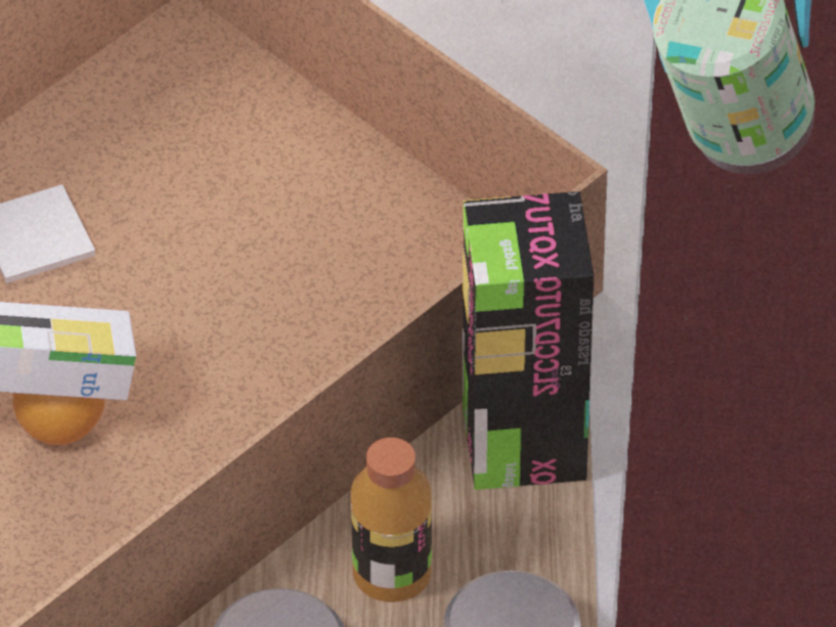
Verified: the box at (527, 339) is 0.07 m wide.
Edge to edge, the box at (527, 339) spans 0.07 m.
